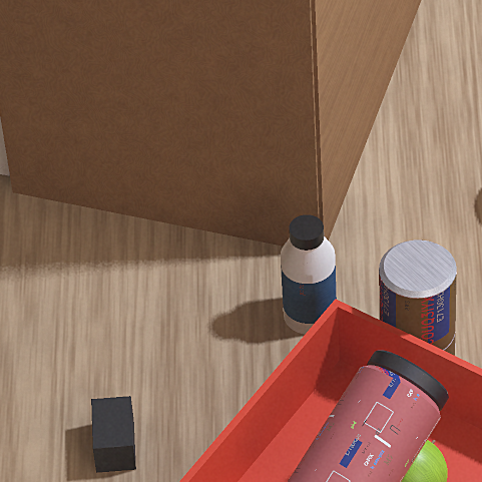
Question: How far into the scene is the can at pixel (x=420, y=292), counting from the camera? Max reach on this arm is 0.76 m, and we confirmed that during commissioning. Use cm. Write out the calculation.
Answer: Real size ≈ 6.5 cm
Endpoints: (379, 296), (455, 297)
Apparent size = sqrt((455 - 379)^2 + (297 - 296)^2) = 76 px
Focal length ≈ 2690 px
Depth = focal length * real size / apparent size = 2690 * 6.5 / 76 = 230.1 cm
